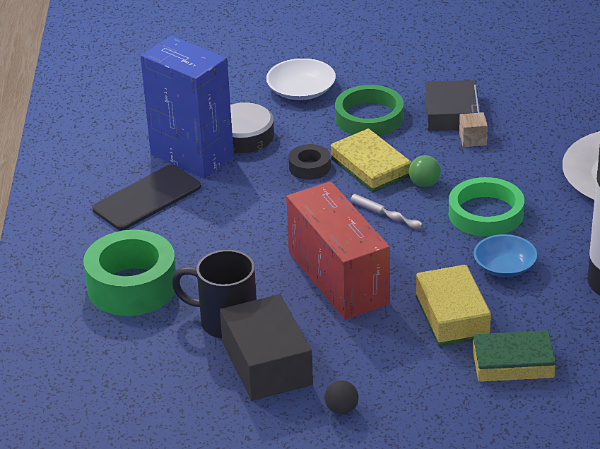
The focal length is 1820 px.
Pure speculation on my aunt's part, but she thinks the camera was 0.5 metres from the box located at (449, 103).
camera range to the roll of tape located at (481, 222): 2.4 metres.
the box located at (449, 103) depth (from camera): 2.6 metres.
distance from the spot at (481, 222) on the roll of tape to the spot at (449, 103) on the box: 0.3 metres.
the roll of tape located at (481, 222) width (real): 0.1 metres.
